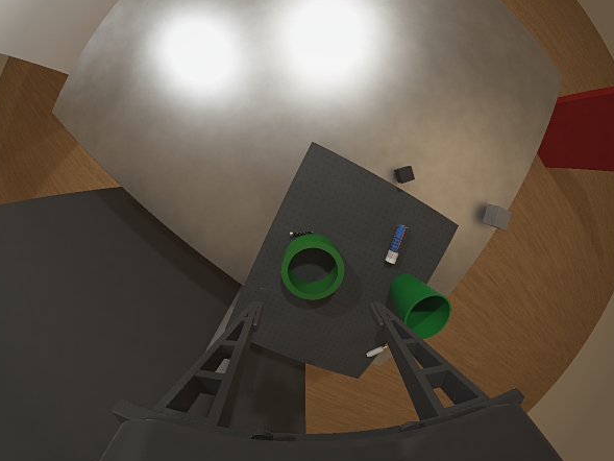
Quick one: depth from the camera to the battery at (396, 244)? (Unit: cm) 39.7
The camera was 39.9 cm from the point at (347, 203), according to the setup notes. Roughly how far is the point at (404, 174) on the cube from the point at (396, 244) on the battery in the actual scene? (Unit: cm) 11.5
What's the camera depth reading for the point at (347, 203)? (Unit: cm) 39.9
